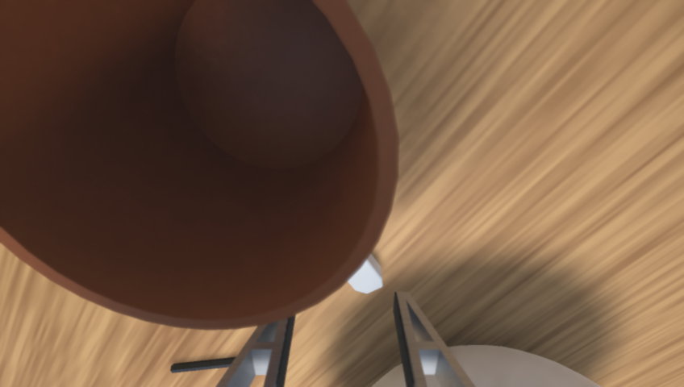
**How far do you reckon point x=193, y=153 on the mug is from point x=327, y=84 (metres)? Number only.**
0.053

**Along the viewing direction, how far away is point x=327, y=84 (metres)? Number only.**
0.117

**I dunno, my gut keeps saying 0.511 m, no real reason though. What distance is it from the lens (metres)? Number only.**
0.117

